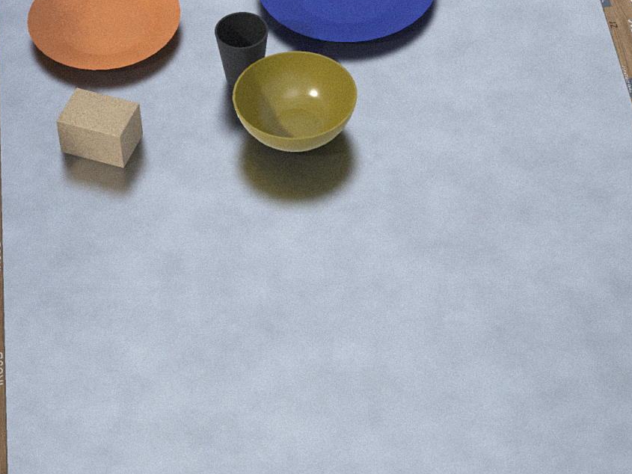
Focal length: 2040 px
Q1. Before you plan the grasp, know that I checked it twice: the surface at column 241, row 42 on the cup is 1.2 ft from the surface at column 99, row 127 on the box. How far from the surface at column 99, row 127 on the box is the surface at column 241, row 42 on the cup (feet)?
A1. 1.2 ft

